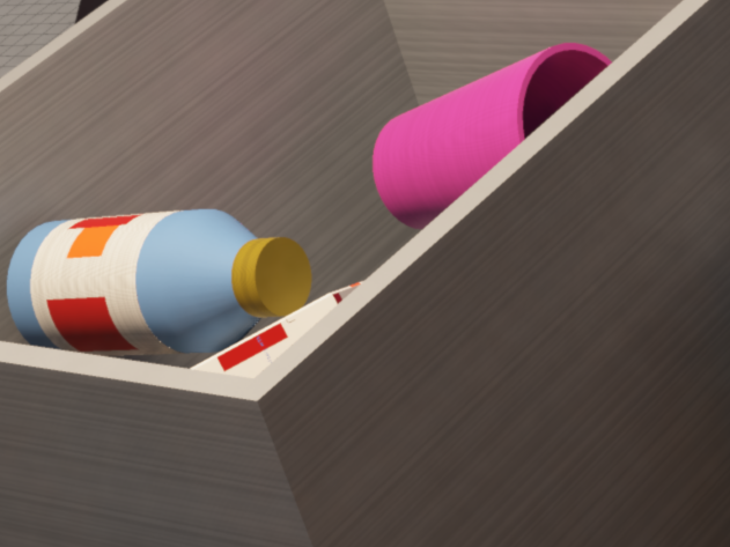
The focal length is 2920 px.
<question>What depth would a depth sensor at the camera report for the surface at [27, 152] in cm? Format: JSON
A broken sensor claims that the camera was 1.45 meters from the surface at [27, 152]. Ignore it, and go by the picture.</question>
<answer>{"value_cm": 119}</answer>
